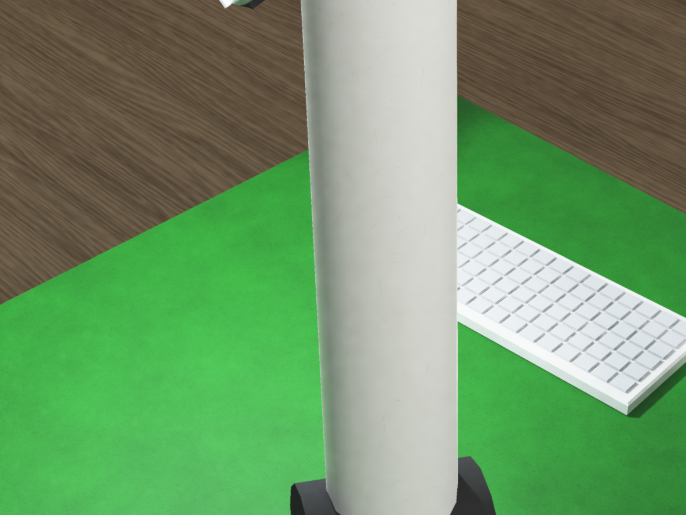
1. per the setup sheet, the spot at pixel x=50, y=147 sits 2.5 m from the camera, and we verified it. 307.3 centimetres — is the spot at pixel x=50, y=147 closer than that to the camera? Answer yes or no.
Yes.
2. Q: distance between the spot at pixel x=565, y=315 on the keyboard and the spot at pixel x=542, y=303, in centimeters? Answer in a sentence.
It comes to 1.9 centimetres.
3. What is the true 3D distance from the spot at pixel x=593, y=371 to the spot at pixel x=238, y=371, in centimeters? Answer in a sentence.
I get 23 centimetres.
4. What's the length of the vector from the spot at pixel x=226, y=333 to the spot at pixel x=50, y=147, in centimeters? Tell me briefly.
Straight line: 156.9 centimetres.
